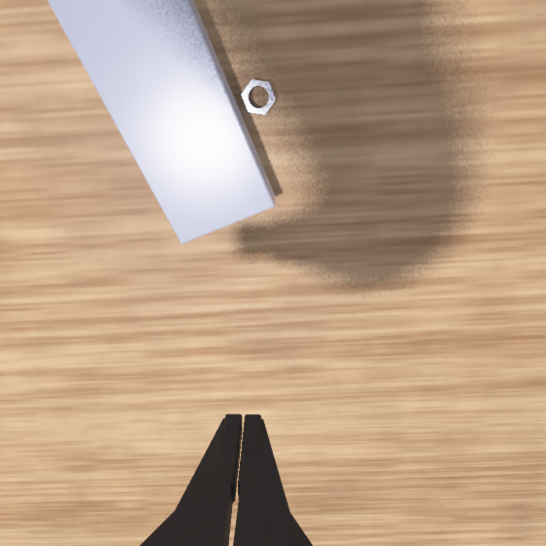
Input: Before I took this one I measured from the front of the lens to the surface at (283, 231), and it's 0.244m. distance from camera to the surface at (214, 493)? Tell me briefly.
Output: Measured from the camera, the surface at (214, 493) is 0.101m away.
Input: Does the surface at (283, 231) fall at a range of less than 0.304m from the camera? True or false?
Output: true
